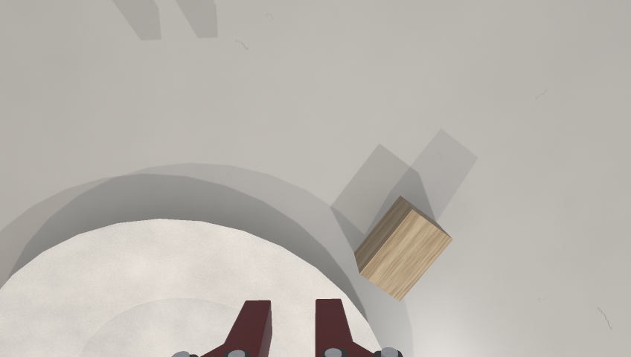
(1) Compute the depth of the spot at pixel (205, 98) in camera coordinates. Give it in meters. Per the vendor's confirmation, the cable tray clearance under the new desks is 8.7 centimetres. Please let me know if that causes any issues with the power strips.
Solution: 0.226
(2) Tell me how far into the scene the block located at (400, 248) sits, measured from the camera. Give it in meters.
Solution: 0.215
